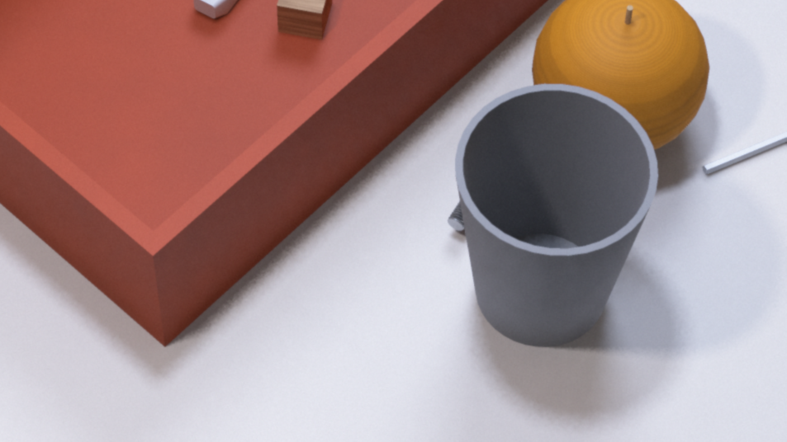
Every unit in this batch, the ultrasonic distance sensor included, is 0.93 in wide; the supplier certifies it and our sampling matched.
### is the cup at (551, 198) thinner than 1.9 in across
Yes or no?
no

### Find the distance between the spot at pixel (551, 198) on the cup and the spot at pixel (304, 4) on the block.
5.7 in

